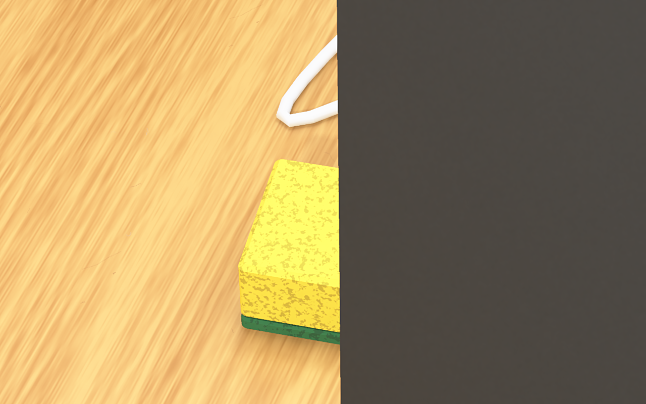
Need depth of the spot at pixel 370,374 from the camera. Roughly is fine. 0.64 meters
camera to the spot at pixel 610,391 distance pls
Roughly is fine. 0.53 meters
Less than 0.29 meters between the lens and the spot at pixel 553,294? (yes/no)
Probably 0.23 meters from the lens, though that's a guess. no
